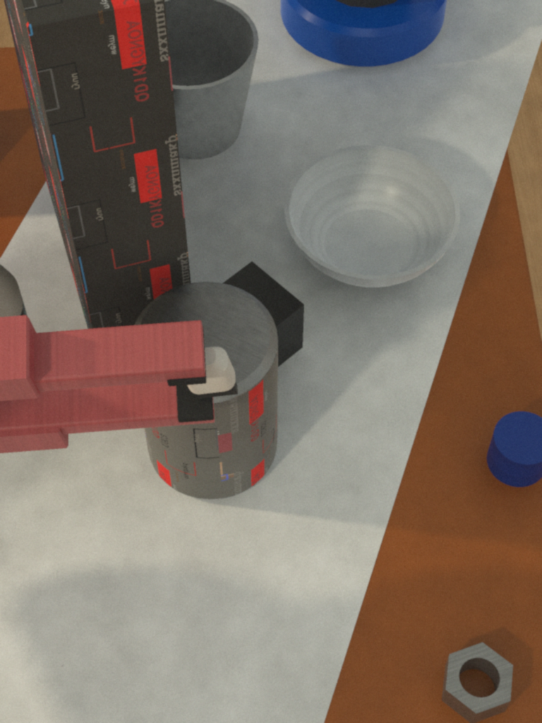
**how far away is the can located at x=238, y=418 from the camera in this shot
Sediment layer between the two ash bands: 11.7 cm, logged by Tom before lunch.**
60.8 cm or so.

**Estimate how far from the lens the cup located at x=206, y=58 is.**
The camera is 82.7 cm from the cup located at x=206, y=58.

